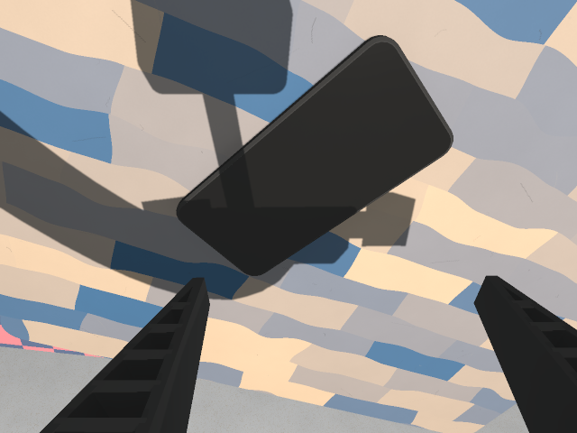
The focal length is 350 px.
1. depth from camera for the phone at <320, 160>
185 mm.
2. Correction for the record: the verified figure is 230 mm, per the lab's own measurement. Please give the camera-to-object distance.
230 mm.
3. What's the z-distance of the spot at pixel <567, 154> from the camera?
239 mm.
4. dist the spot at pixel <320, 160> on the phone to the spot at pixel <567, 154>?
170 mm.
